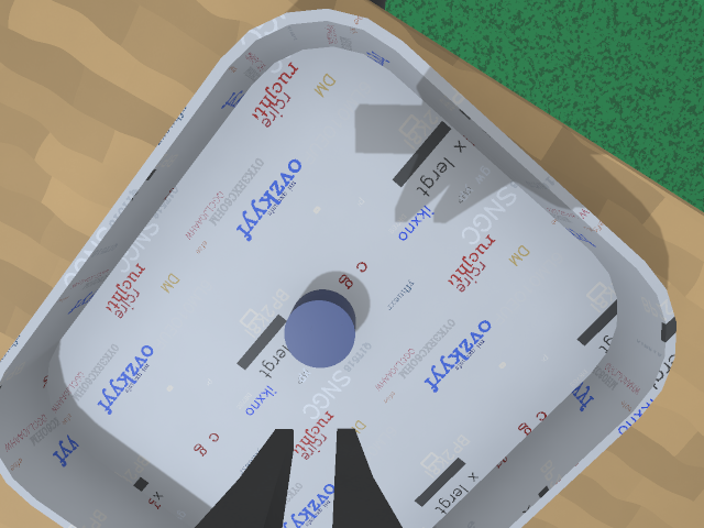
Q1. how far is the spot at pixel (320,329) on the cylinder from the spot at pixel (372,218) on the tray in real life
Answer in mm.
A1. 64

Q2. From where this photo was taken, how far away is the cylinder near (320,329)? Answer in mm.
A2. 241

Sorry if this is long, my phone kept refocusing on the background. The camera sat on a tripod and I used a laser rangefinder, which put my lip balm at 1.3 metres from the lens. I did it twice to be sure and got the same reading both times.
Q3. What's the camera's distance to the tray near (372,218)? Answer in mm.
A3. 251

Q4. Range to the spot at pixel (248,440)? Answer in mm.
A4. 279

